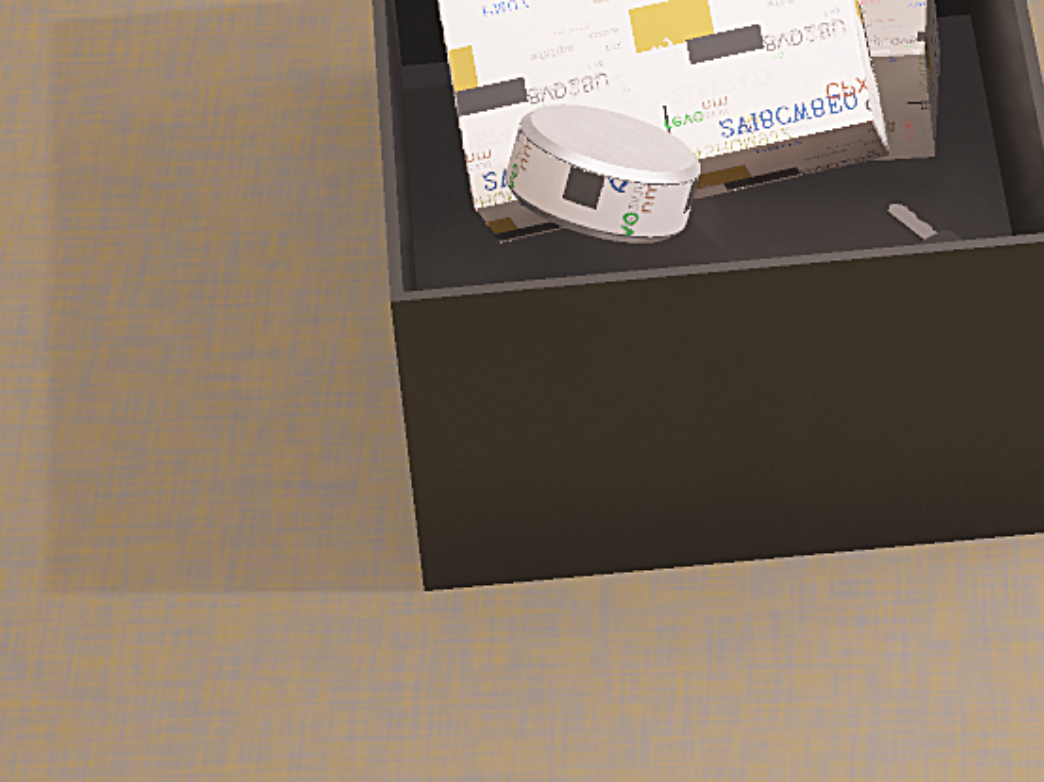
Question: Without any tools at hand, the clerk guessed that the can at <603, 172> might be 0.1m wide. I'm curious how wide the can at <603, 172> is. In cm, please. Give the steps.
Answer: Depth ≈ 266.2 cm
Endpoints: (514, 148), (692, 199)
Apparent size = √((692 − 514)² + (199 − 148)²) = 185 px
Focal length ≈ 5900 px
Real size = depth × apparent size ÷ focal length = 266.2 × 185 ÷ 5900 = 8.3 cm
